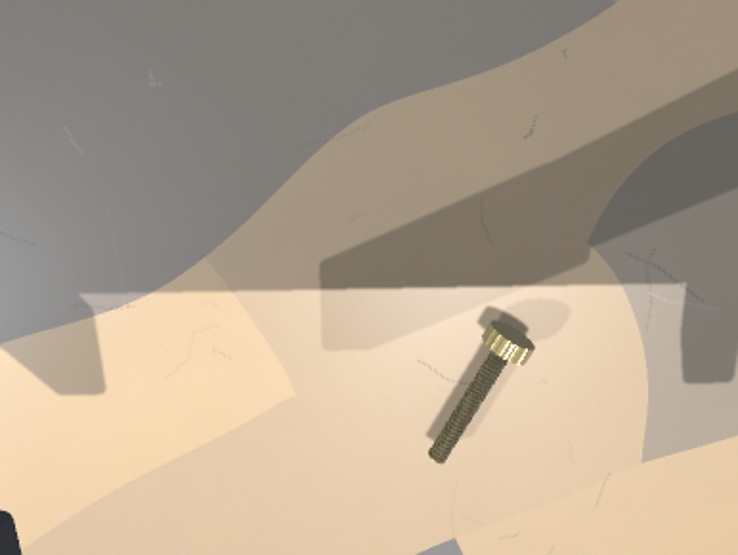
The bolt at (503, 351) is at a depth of 4.6 inches.
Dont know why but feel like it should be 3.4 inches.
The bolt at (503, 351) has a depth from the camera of 4.6 inches.
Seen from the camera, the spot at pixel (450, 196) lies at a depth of 4.6 inches.
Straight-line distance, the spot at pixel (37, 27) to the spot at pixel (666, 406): 5.4 inches.
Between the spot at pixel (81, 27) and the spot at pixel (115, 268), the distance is 1.7 inches.
